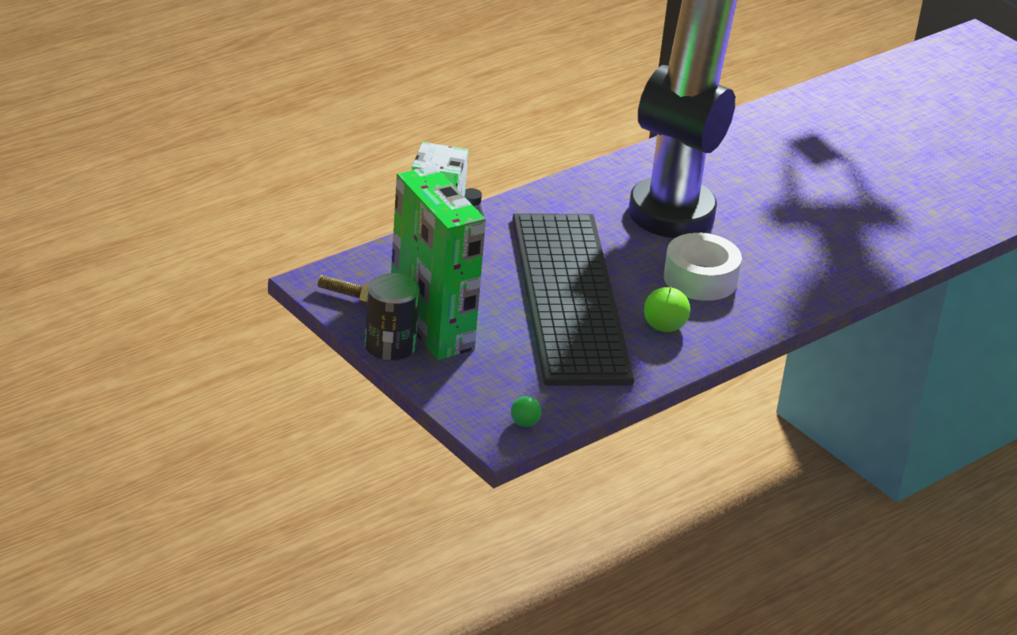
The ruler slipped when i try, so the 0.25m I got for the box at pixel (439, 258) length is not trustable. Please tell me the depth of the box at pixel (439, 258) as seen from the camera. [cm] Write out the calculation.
Actual span ~ 26.1 cm
Endpoints: (432, 353), (442, 174)
Span in pixels = sqrt((442 - 432)**2 + (353 - 174)**2) = 179 px
Focal length ~ 2230 px
Depth = focal length * actual span / span in pixels = 2230 * 26.1 / 179 = 325.2 cm
